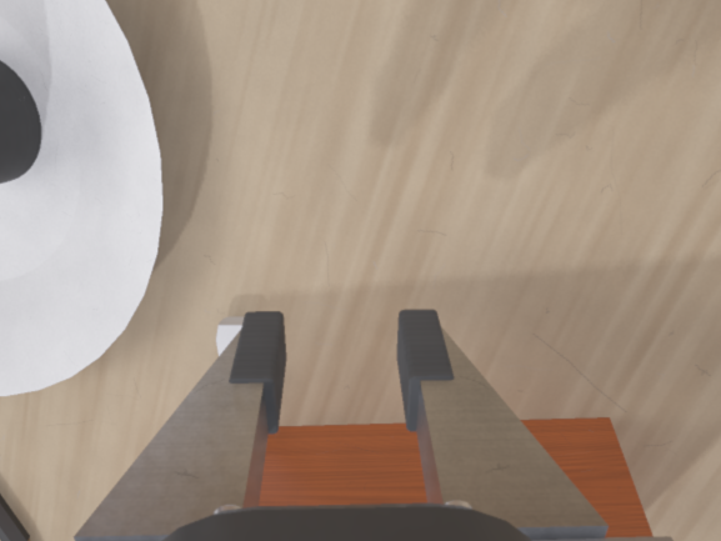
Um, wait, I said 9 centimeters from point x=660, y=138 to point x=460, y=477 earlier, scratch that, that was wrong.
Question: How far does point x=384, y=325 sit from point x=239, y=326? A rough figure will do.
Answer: roughly 5 centimeters

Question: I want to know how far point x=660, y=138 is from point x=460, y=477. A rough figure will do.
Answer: roughly 12 centimeters

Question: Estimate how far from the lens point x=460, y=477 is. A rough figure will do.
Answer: roughly 11 centimeters

